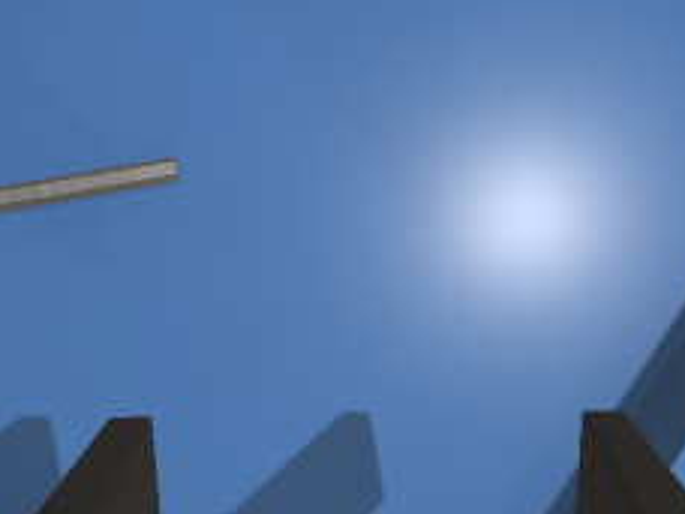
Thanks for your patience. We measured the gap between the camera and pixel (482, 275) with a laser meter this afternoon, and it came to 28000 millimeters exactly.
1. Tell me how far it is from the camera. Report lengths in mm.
28000 millimeters can't be right. It looks like about 183 millimeters.
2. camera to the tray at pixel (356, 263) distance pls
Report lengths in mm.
180 millimeters
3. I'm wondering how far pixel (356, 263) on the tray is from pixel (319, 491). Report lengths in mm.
50 millimeters
